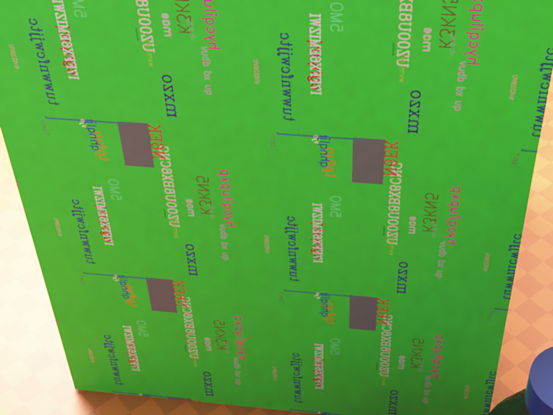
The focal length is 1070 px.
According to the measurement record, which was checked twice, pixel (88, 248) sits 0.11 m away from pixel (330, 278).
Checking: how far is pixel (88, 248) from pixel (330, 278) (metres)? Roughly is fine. 0.11 m
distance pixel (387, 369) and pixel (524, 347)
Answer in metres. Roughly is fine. 0.1 m
